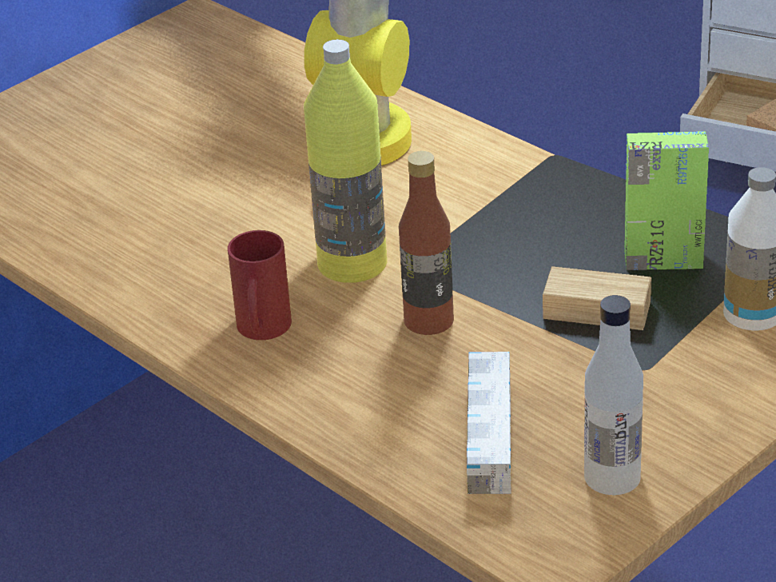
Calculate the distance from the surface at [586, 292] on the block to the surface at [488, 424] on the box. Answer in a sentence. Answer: I get 27 centimeters.
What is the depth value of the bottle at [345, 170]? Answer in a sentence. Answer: The bottle at [345, 170] sits about 234 centimeters away.
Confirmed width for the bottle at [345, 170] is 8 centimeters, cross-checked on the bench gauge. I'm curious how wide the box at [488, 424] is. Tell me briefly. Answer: 4 centimeters
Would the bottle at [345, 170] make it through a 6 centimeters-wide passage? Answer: No
